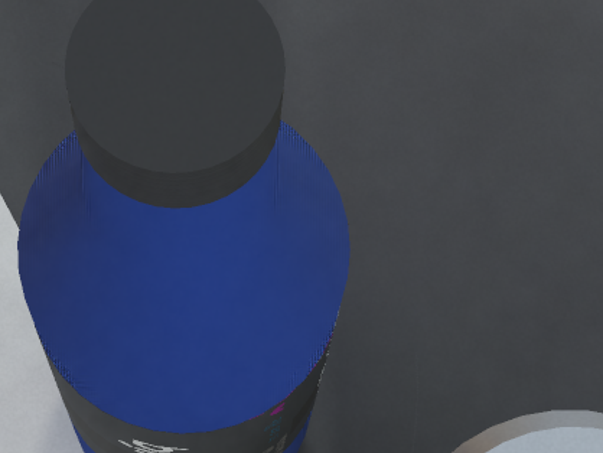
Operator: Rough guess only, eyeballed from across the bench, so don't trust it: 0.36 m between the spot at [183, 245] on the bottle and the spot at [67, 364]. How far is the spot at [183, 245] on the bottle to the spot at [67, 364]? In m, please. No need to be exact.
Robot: ~0.06 m.
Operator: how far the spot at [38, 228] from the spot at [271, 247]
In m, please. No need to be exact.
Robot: ~0.05 m.
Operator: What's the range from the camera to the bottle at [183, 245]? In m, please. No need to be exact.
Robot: ~0.3 m.
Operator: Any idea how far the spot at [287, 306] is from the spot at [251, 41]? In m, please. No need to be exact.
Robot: ~0.08 m.
